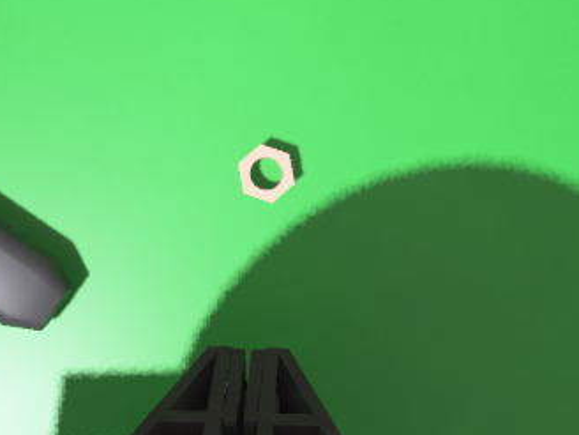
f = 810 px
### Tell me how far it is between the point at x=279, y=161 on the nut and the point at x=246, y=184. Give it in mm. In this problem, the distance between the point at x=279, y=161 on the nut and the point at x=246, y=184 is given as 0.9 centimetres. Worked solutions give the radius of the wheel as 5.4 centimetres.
9

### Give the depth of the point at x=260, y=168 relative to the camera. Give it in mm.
185

